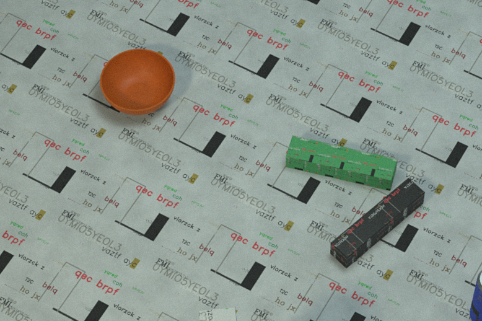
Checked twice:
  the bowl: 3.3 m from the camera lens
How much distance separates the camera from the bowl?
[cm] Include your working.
Distance from the camera: about 330.0 cm (given)
Answer: 330.0 cm
